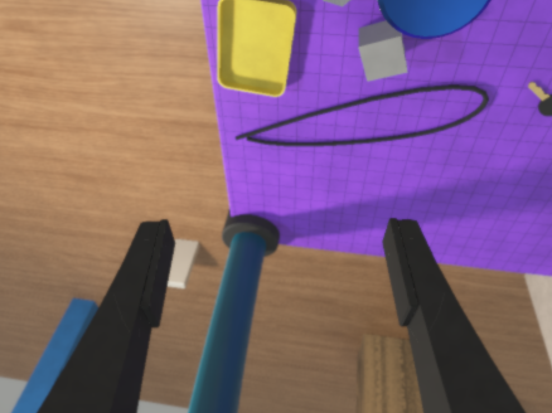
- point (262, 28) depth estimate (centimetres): 39.9
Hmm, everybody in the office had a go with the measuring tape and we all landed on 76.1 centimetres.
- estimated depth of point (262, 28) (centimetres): 76.1
